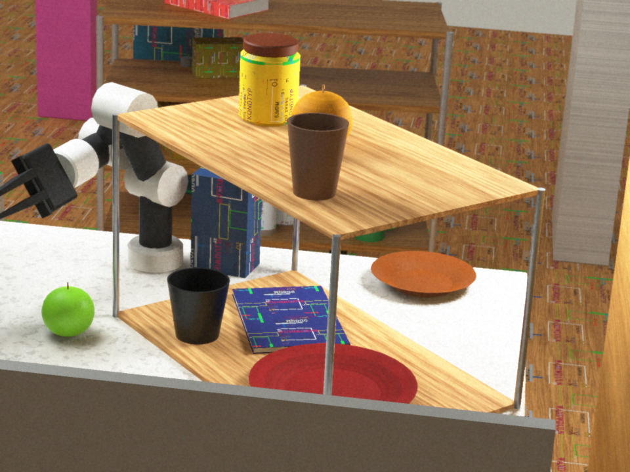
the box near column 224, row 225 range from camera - 2.19 m
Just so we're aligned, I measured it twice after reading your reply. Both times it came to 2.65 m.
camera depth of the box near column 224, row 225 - 2.65 m
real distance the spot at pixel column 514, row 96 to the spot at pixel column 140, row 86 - 2.85 m
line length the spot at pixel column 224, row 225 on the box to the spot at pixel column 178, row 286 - 0.25 m
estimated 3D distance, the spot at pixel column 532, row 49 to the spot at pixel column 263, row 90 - 5.35 m
